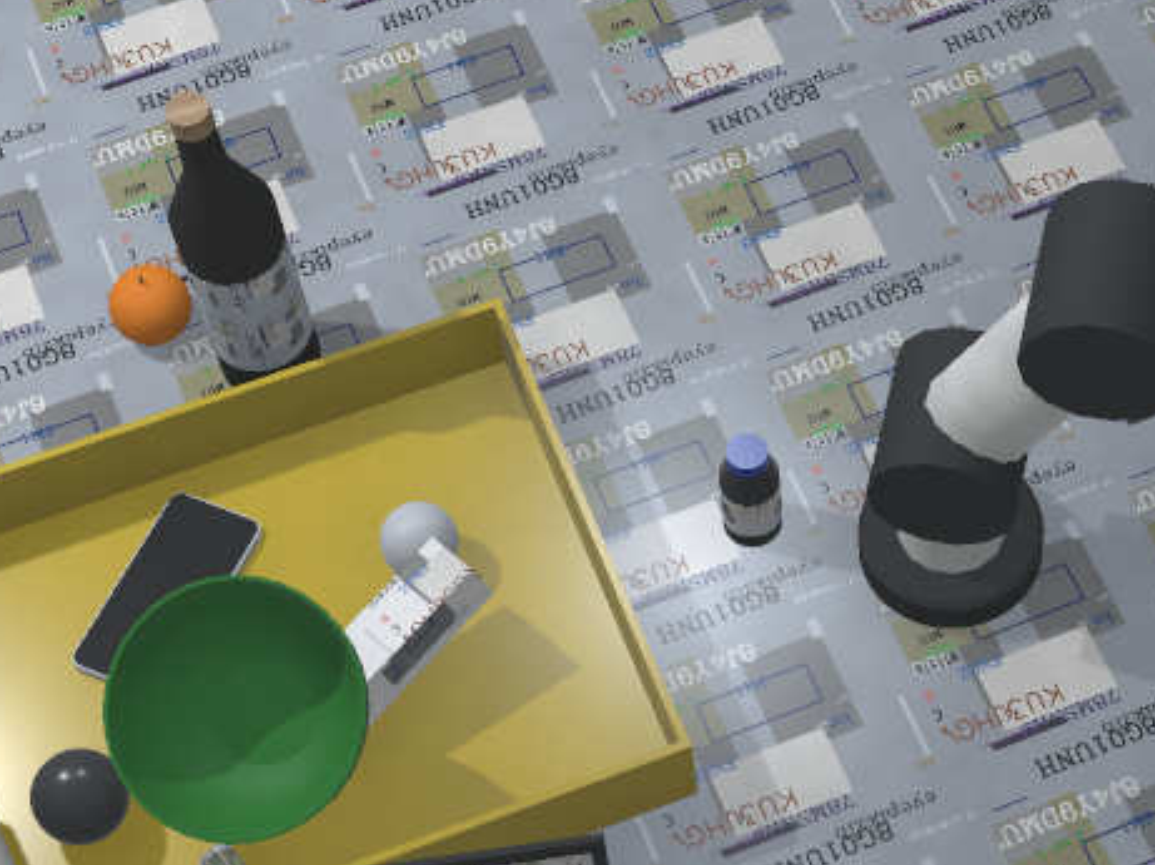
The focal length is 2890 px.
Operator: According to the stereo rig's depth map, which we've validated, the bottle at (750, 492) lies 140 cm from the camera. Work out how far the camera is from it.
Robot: You said it's 140 cm.
